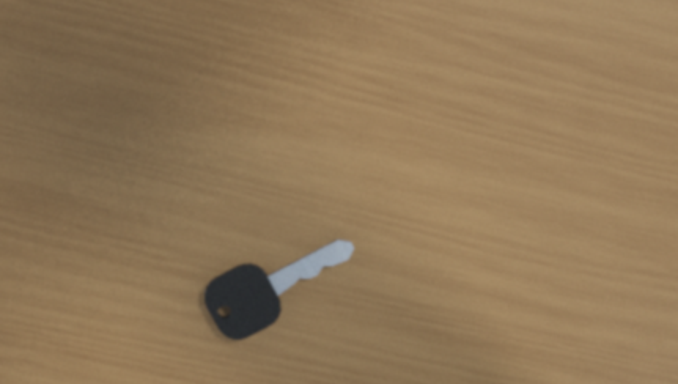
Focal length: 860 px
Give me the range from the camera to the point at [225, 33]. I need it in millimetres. 240 millimeters
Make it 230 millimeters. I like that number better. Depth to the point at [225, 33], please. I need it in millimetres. 240 millimeters
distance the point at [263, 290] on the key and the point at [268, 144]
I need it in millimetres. 43 millimeters
